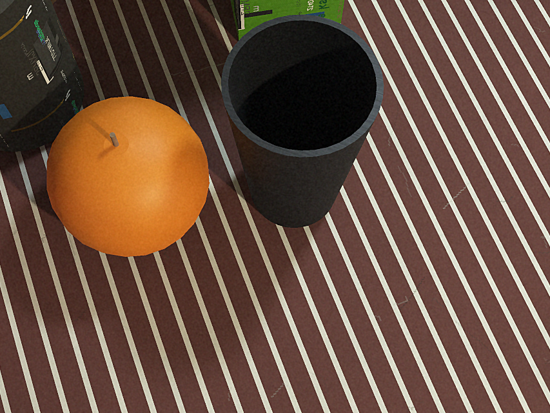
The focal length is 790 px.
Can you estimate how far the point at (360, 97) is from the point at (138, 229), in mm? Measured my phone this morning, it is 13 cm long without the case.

About 121mm, straight-line.

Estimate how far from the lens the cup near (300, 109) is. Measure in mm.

410mm or so.

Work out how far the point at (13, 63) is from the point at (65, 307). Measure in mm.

Somewhere around 129mm.

